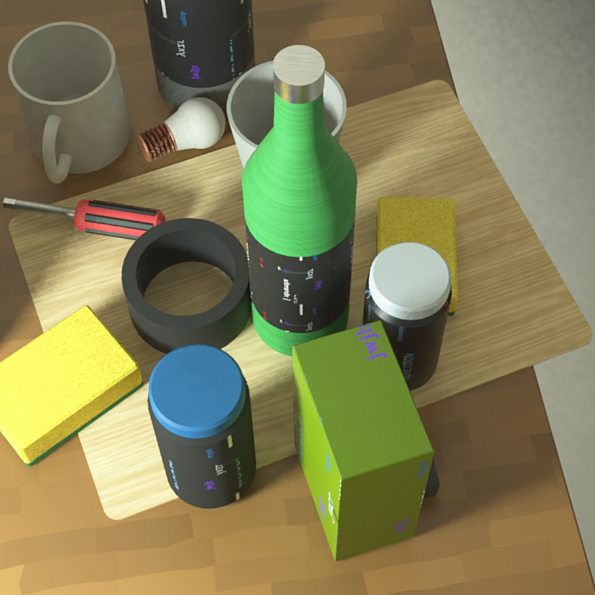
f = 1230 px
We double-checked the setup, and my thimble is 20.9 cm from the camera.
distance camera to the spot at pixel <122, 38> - 111.7 cm.
